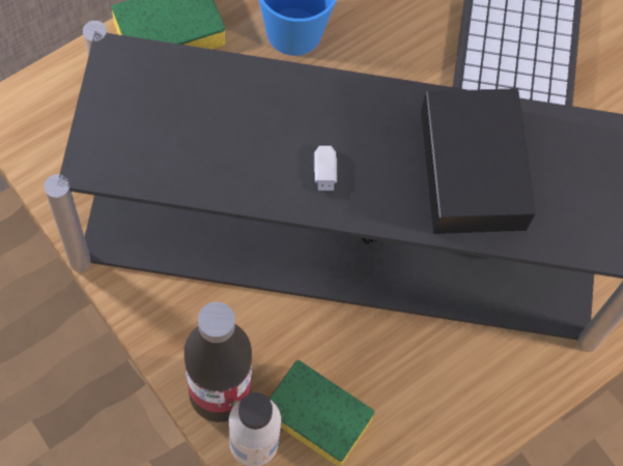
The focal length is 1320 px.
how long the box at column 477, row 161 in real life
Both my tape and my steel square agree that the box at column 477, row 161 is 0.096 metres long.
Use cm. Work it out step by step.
Real size ≈ 9.6 cm (your figure)
So the length is 9.6 cm.
